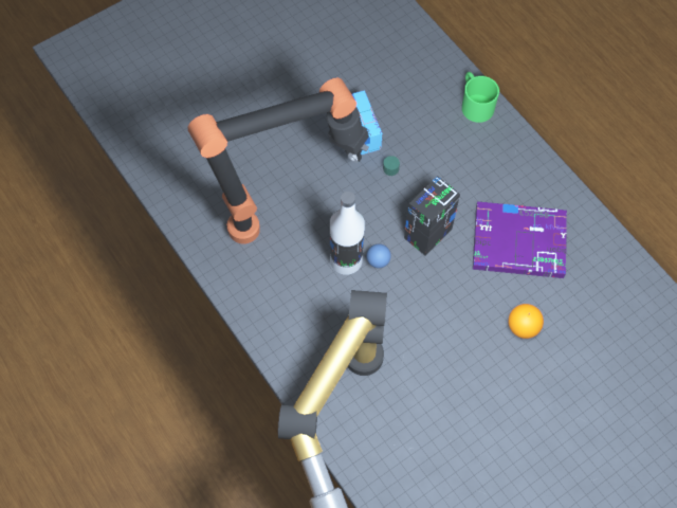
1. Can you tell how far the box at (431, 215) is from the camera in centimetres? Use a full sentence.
Measured from the camera, the box at (431, 215) is 227 cm away.
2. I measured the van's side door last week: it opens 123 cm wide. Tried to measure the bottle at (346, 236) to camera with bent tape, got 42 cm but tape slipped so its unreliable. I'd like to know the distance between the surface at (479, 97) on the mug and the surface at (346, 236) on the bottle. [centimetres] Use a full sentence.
A straight line from the surface at (479, 97) on the mug to the surface at (346, 236) on the bottle would be 63 cm long.
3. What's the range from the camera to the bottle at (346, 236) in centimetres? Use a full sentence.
In camera coordinates, the bottle at (346, 236) has a depth of 222 cm.
